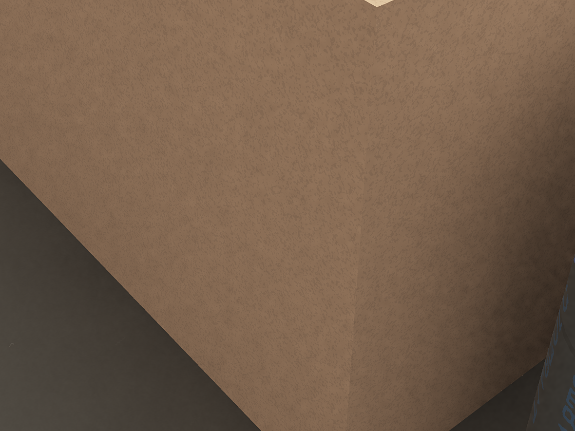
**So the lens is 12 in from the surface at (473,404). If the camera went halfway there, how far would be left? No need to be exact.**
6 in

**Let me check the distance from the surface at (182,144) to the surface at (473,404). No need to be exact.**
about 5 in

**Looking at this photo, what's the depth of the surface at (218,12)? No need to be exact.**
about 8 in

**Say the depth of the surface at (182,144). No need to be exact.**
about 10 in

